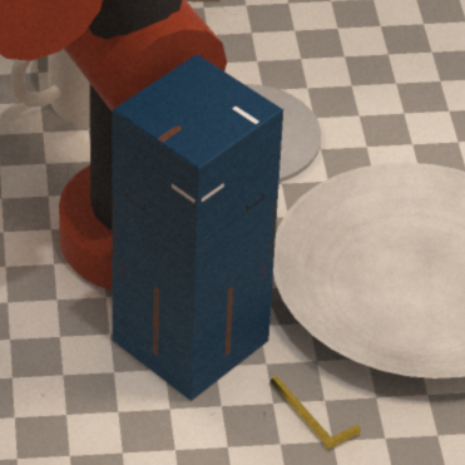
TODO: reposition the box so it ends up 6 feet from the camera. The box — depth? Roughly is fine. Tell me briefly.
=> Estimated at 4 feet.
